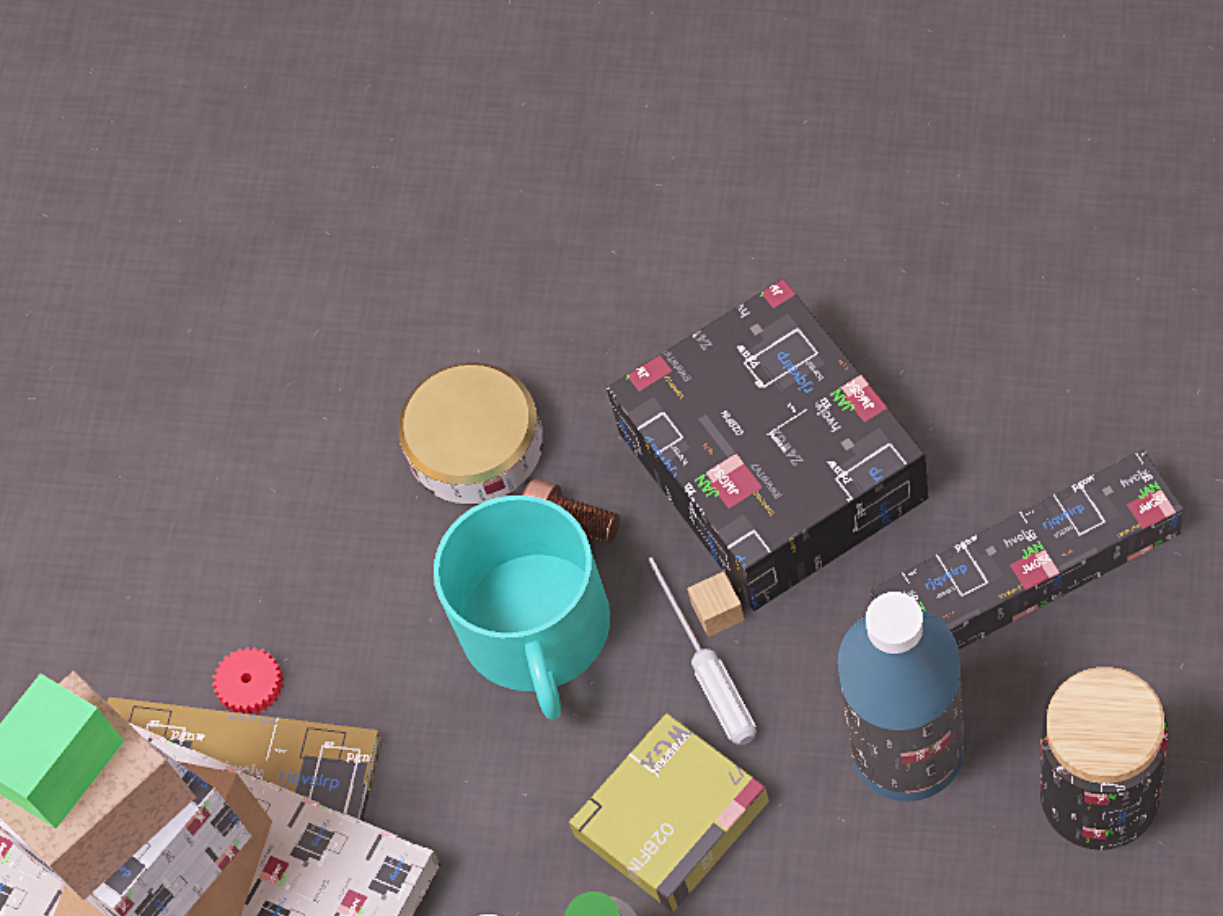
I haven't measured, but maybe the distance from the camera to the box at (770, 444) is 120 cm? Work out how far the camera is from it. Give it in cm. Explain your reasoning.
Actual size ≈ 13.6 cm
Opposite edges: (679, 509), (858, 374)
Size in pixels = √((858 - 679)² + (509 - 374)²) = 224 px
Focal length ≈ 2730 px
Distance from the camera = focal length · actual size / size in pixels = 2730 · 13.6 / 224 = 165.8 cm
